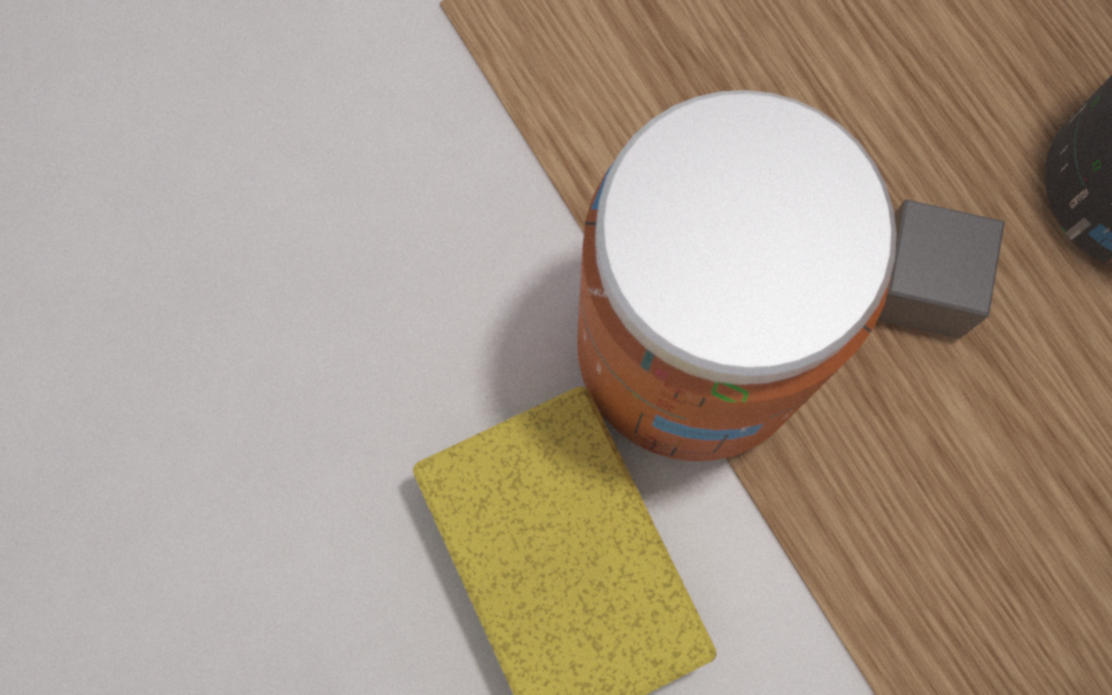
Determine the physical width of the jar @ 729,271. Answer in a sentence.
I'd estimate 0.08 meters.
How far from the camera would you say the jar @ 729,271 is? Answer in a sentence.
I'd say 0.326 meters.
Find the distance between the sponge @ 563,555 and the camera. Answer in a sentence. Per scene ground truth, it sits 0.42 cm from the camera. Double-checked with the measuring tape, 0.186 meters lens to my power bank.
That 0.42 cm doesn't fit this picture. I'd estimate 0.42 meters.
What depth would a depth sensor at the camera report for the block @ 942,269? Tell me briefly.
0.433 meters or so.
